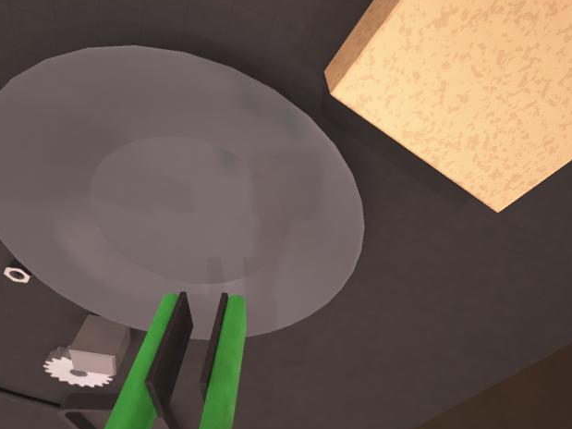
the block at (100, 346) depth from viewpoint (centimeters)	21.3
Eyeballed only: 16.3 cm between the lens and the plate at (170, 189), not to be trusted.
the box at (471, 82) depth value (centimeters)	9.8
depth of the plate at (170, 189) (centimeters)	15.3
